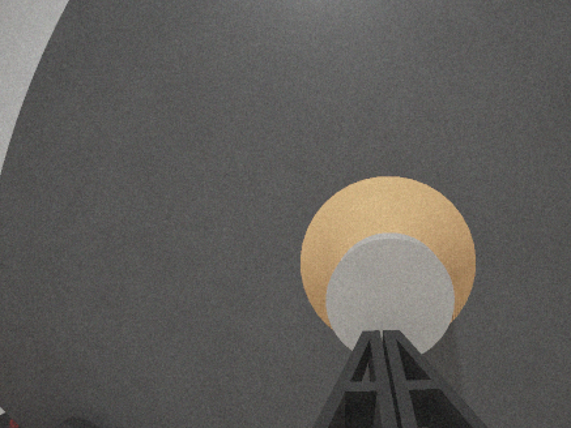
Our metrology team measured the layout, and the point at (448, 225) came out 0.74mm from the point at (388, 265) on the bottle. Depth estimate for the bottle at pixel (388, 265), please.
about 85mm
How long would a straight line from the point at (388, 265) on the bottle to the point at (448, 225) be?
It looks closer to 41mm, so I'd double-check that 0.74mm.
